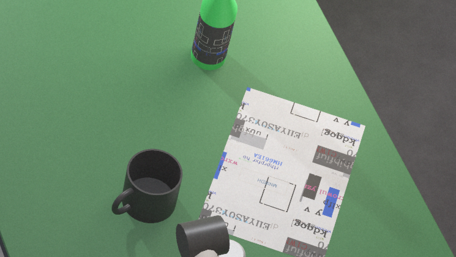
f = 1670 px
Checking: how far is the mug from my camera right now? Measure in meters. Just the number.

2.7

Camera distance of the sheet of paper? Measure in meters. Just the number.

2.75

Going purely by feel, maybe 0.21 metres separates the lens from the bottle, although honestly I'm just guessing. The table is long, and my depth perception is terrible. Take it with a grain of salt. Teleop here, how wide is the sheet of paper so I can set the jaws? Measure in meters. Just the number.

0.21

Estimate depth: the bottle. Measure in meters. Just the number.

2.77

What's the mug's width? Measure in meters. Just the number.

0.09

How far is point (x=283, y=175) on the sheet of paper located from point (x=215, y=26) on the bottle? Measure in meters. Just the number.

0.27

